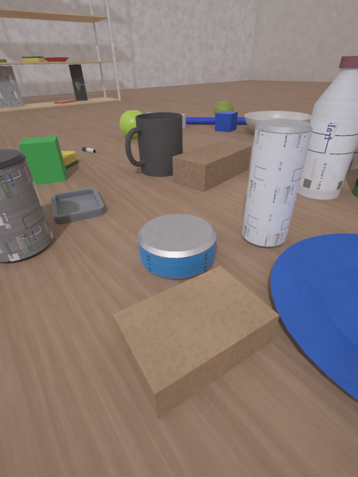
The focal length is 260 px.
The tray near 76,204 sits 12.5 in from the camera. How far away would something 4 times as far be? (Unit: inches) 50
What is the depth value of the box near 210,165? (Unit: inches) 13.2
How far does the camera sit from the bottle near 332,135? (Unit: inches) 11
